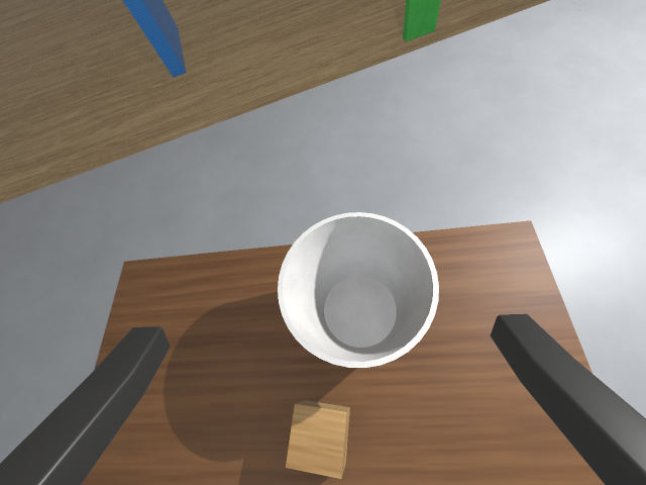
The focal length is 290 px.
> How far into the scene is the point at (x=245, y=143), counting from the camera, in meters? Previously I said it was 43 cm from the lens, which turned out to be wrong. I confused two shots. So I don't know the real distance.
around 0.339 metres
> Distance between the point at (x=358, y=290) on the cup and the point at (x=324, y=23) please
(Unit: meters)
around 2.006 metres
